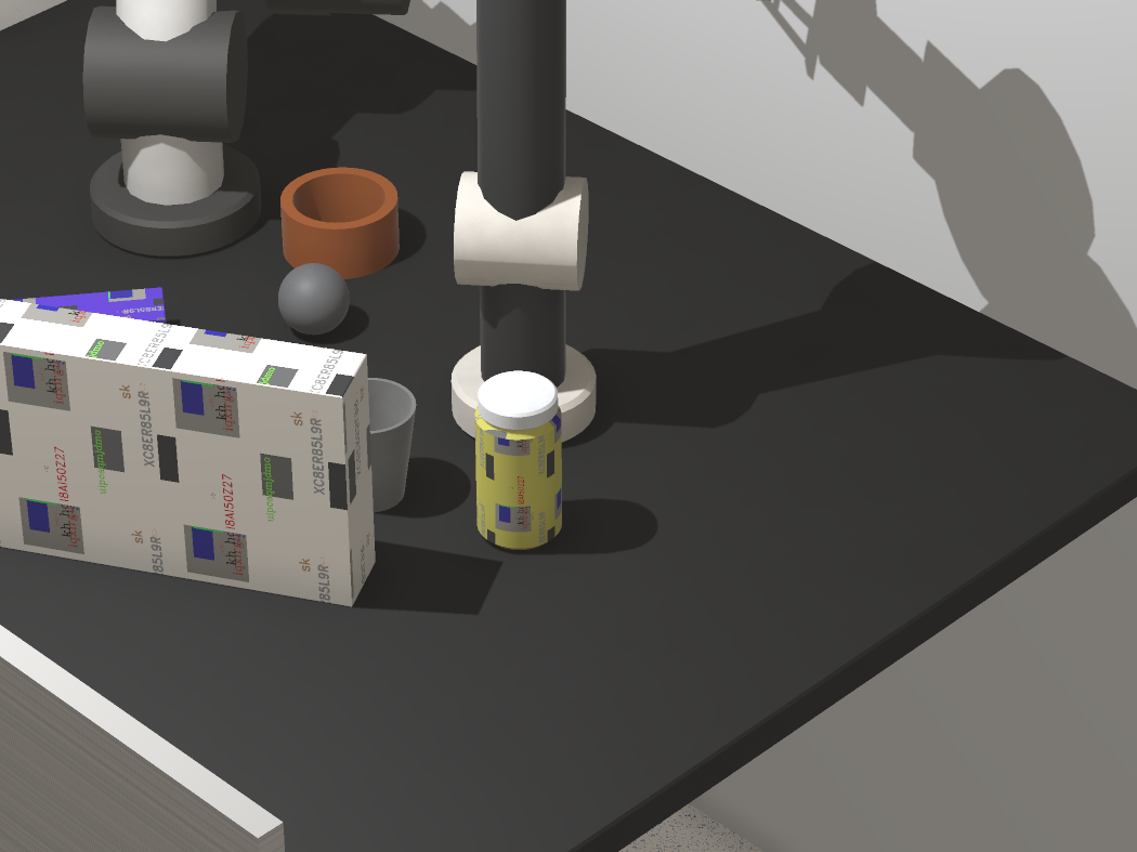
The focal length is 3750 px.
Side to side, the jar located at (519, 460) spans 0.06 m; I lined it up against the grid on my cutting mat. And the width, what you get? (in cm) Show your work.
True size ≈ 6.0 cm (your figure)
So the width is 6.0 cm.
